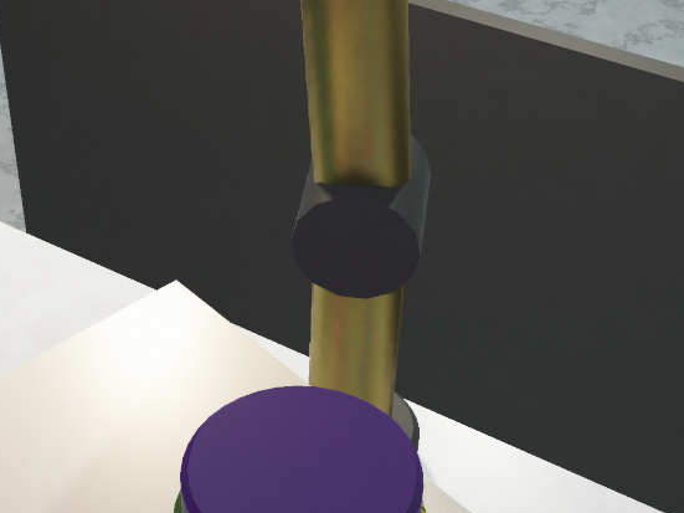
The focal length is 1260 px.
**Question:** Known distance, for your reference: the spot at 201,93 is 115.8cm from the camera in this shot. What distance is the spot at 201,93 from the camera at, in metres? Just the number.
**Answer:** 1.158

